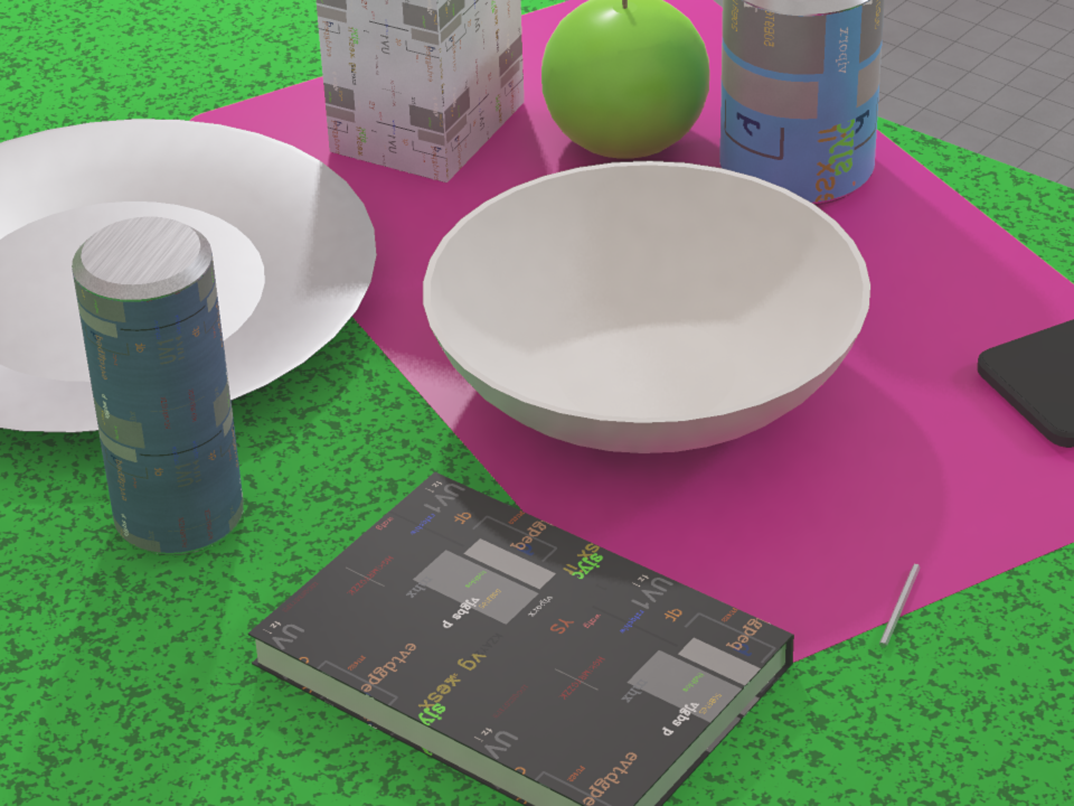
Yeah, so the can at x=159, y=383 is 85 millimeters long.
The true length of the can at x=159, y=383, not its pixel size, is 85 millimeters.
